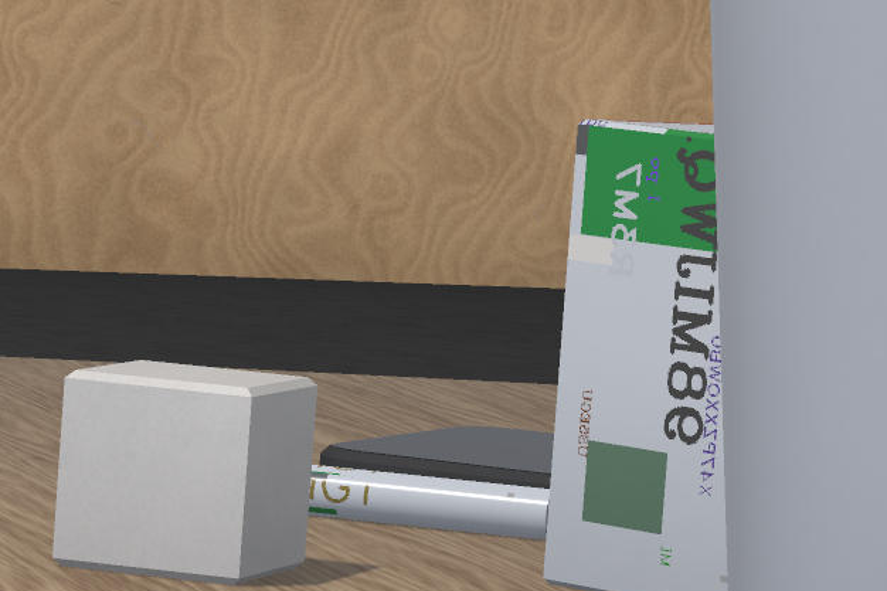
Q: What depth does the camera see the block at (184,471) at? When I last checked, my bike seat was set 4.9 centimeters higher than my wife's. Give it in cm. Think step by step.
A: True span ≈ 4.0 cm
Opposite edges: (59, 463), (310, 481)
Span in pixels = √((310 − 59)² + (481 − 463)²) = 252 px
Focal length ≈ 5760 px
Depth = focal length × true span / span in pixels = 5760 × 4.0 / 252 = 91.4 cm
